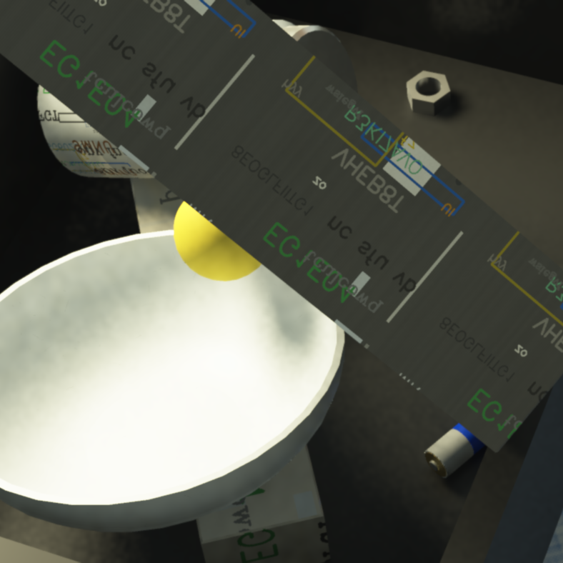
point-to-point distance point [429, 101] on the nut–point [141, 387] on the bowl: 22 centimetres
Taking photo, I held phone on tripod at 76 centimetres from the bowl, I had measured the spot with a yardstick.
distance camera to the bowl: 76 centimetres
